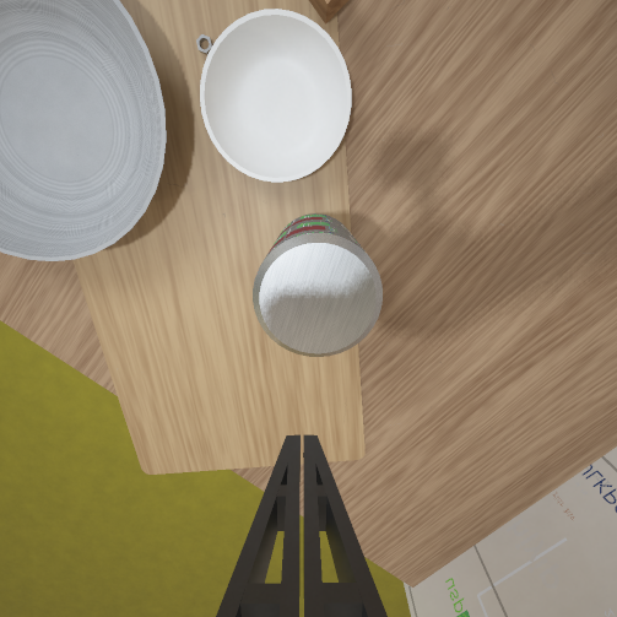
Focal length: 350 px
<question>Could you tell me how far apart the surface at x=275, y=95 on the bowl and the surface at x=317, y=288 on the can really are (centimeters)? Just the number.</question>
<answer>16.2</answer>
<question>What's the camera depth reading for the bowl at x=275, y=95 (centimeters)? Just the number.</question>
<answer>24.8</answer>
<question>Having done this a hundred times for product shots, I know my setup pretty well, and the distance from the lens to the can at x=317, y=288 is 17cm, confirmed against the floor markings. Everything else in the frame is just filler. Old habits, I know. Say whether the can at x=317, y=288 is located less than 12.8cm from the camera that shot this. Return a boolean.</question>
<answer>False</answer>
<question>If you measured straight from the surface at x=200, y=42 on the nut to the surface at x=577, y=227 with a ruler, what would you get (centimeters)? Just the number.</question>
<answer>30.9</answer>
